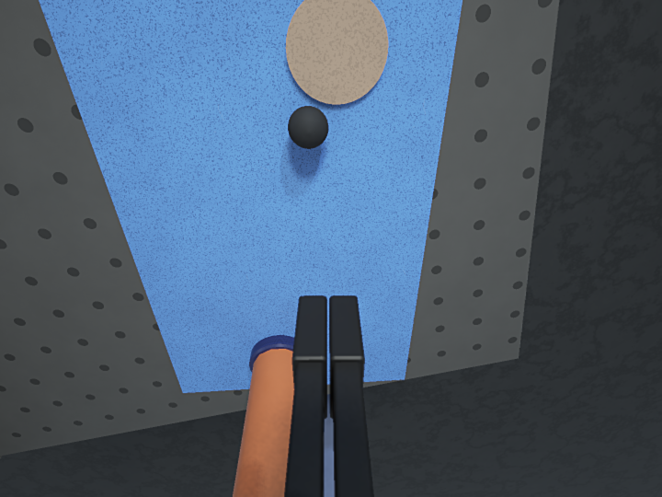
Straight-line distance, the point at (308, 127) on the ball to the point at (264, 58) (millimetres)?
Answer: 77 millimeters
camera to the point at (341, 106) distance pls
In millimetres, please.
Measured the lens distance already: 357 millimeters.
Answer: 357 millimeters
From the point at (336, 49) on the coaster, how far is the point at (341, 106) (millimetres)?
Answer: 51 millimeters
